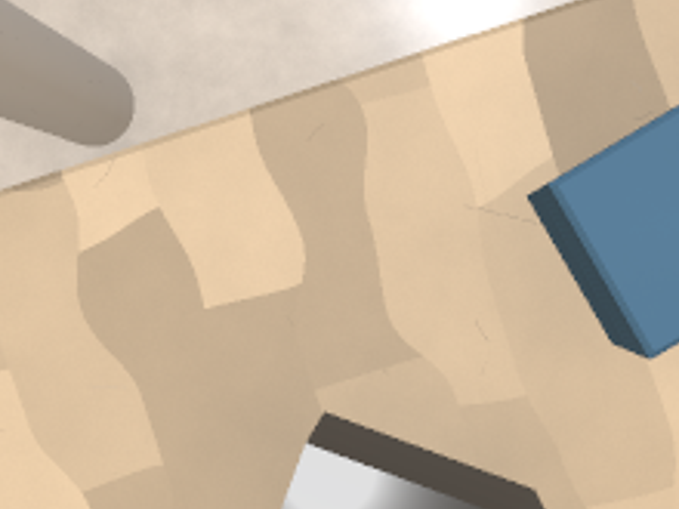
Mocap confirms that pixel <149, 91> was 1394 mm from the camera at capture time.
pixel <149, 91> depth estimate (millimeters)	1394
